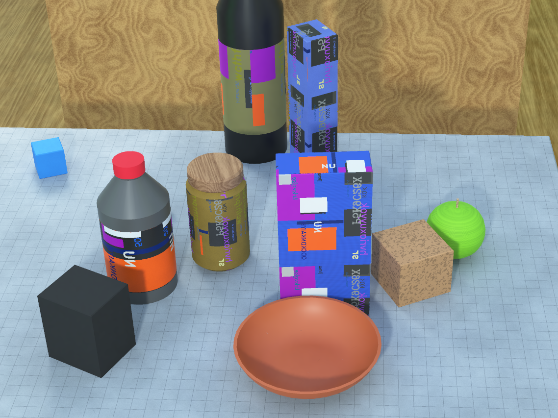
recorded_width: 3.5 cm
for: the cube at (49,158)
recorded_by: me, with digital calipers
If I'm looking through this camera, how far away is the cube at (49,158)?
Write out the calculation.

Physical size ~ 3.5 cm (given)
Edges: (34, 160), (64, 154)
Apparent size = sqrt((64 - 34)**2 + (160 - 154)**2) = 31 px
Focal length ~ 1080 px
Depth = focal length * physical size / apparent size = 1080 * 3.5 / 31 = 121.9 cm
